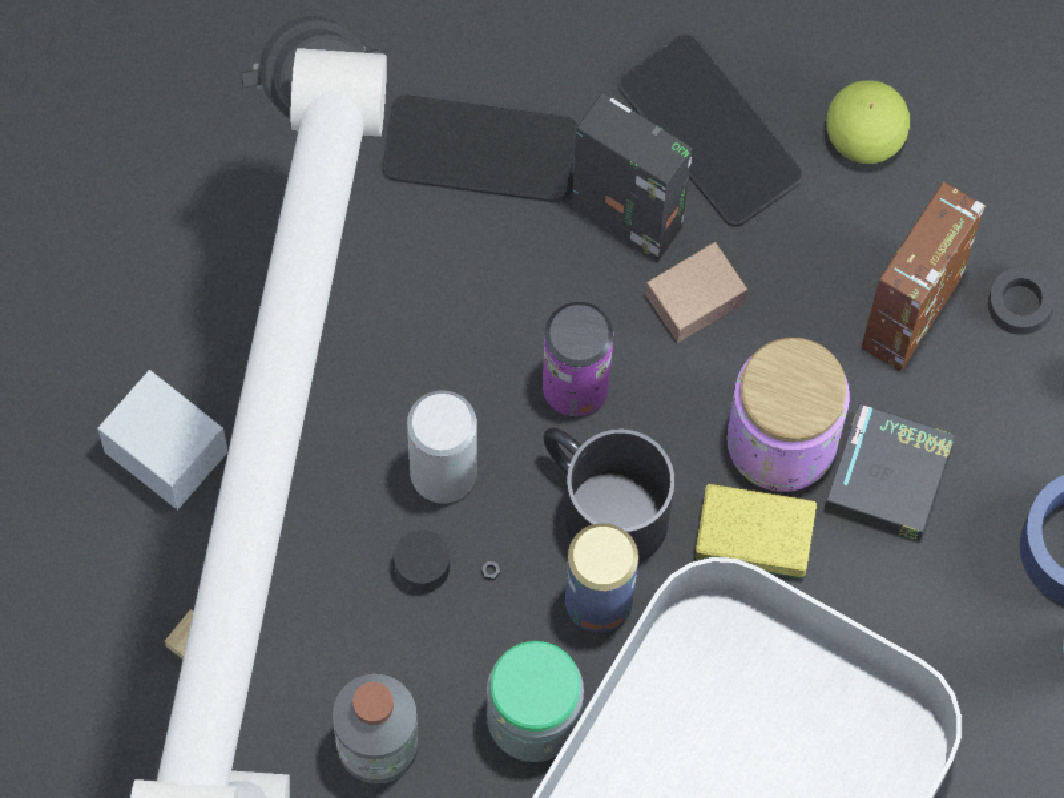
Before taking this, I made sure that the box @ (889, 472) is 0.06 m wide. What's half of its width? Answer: 0.03 m
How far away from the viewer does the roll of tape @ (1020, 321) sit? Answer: 2.53 m
